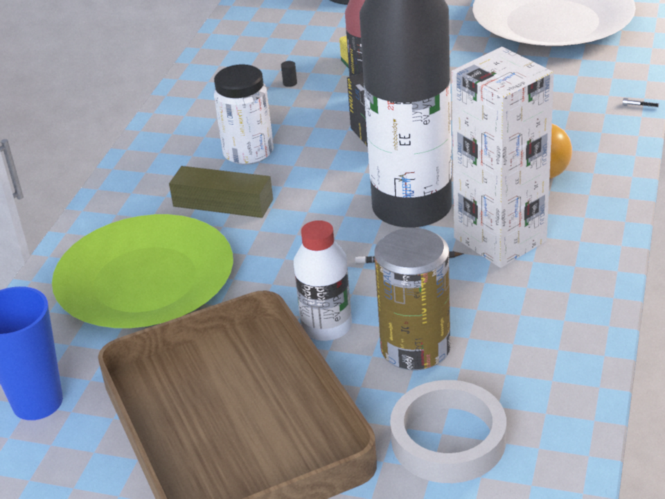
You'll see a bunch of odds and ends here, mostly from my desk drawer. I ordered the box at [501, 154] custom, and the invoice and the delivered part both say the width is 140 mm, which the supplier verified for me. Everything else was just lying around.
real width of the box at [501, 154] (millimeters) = 140
